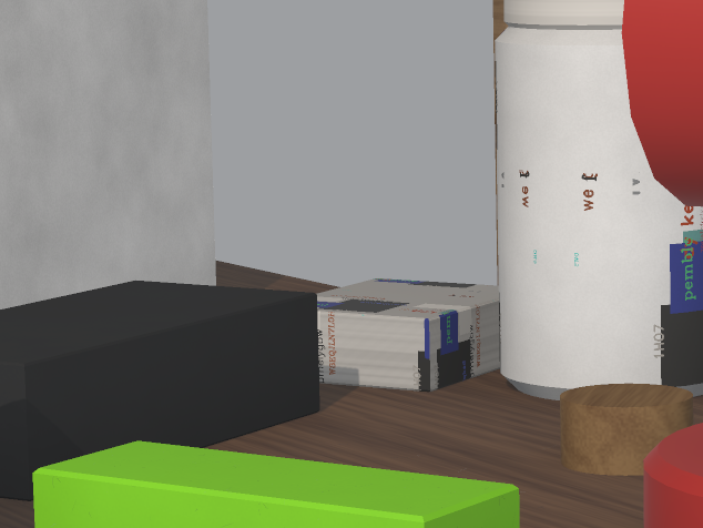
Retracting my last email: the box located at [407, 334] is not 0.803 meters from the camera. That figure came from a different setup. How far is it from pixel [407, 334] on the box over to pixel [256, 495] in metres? 0.352
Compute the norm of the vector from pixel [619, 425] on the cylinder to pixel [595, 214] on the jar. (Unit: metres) 0.132
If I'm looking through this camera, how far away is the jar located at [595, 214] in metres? 1.03
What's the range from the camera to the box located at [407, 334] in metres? 1.076
